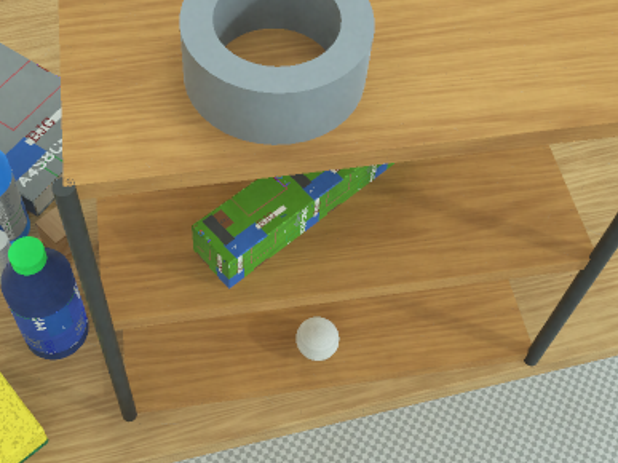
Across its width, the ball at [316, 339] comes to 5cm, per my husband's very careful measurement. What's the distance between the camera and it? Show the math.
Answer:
Actual size ~ 5.0 cm (your figure)
Endpoints: (296, 339), (337, 339)
Size in pixels = 337 - 296 = 41 px
Focal length ~ 880 px
Distance = focal length * actual size / size in pixels = 880 * 5.0 / 41 = 107.3 cm
